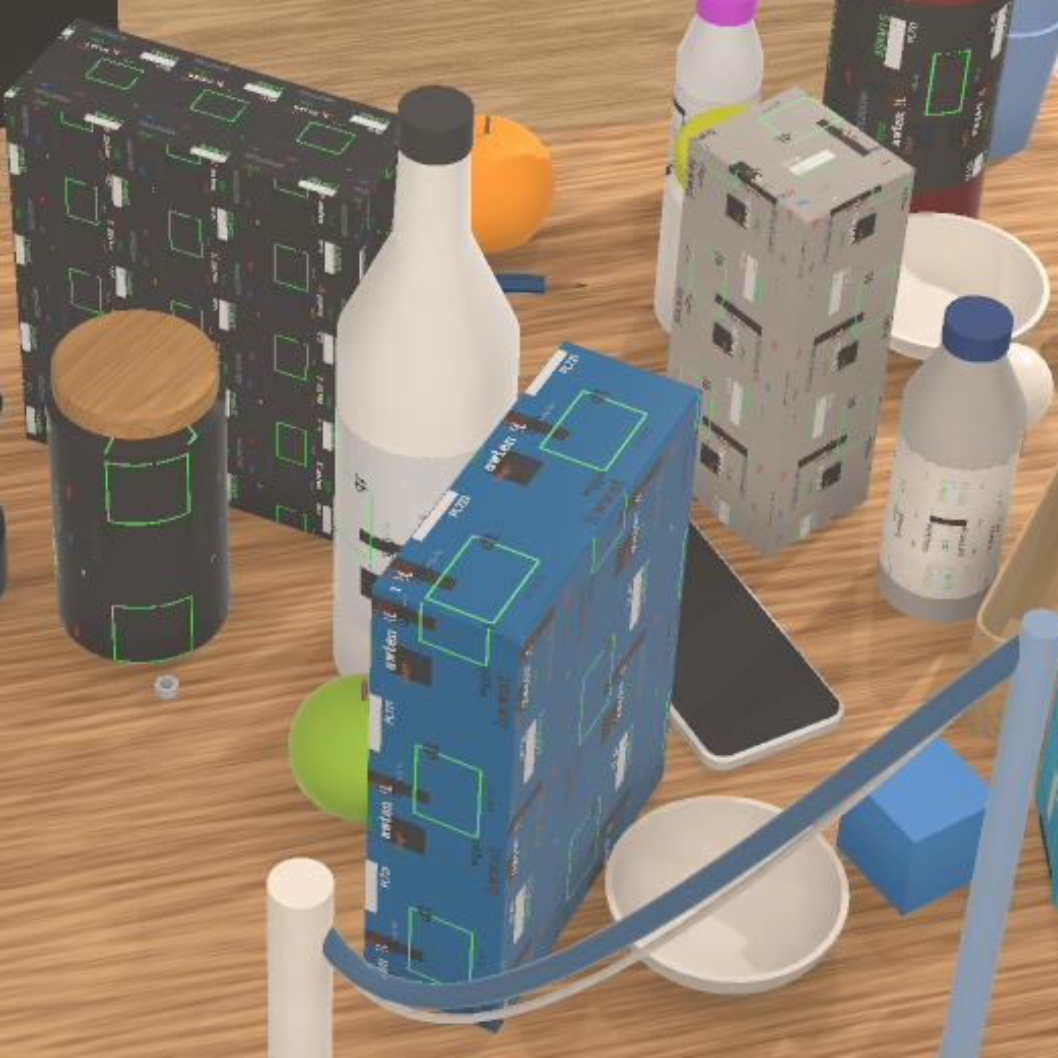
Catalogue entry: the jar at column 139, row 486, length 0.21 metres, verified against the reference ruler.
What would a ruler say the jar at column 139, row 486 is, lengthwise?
0.21 metres end to end.
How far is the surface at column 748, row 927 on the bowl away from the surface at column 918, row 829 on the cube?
I get 0.11 metres.
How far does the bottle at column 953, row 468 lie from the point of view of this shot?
2.05 metres from the camera.
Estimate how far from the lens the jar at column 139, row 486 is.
The depth is 1.97 metres.
